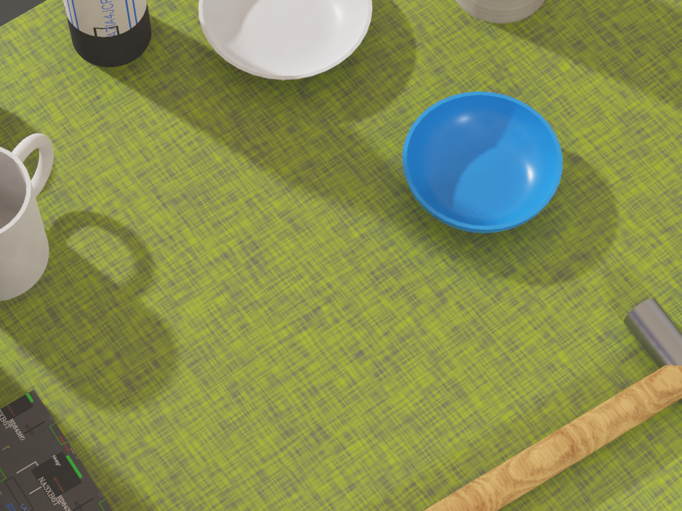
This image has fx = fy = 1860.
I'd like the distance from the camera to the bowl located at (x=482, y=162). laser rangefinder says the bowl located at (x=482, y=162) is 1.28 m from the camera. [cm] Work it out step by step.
Depth = 128.0 cm (your figure)
Answer: 128.0 cm
